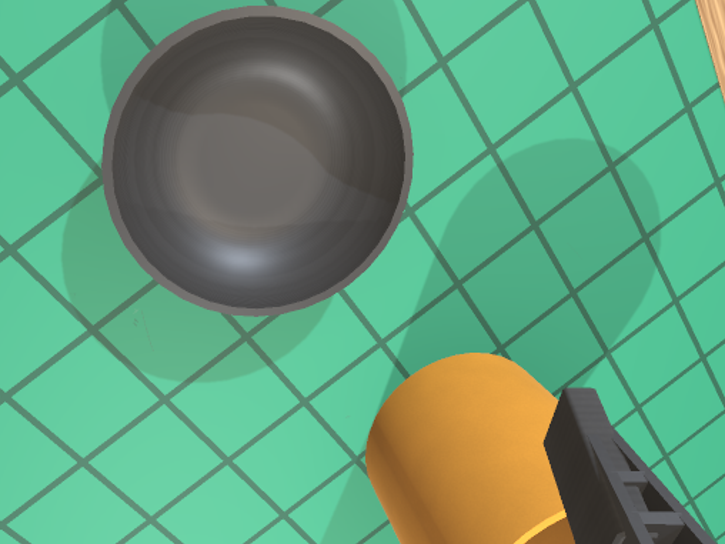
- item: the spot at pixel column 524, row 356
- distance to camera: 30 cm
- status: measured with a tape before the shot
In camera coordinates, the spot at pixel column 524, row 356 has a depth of 30 cm.
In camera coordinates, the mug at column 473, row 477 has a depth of 23 cm.
